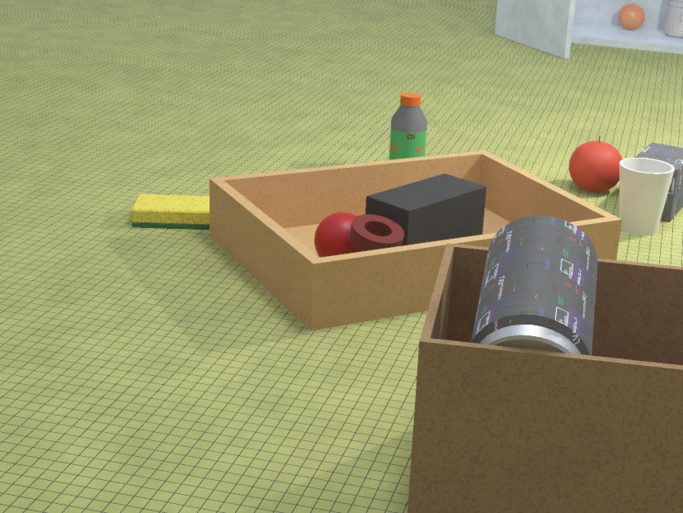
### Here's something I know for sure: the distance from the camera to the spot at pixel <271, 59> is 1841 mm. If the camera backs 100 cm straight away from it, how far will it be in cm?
284.1 cm

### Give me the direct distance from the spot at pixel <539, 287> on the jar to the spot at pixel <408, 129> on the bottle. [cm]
65.9 cm

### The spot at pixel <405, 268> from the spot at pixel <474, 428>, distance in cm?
32.7 cm

